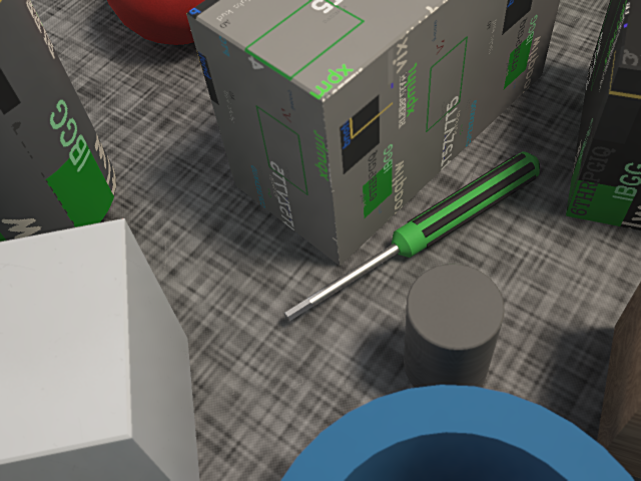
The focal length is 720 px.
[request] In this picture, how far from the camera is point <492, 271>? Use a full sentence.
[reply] Point <492, 271> is at a depth of 27 cm.
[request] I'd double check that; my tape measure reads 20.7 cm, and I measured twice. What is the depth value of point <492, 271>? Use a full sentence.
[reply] The camera is separated from point <492, 271> by 20.7 cm.
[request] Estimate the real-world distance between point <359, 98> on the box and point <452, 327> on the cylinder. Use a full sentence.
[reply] The vector from point <359, 98> on the box to point <452, 327> on the cylinder has a length of 5.6 cm.
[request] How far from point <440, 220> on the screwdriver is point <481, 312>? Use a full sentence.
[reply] The Euclidean distance from point <440, 220> on the screwdriver to point <481, 312> measures 4.8 cm.
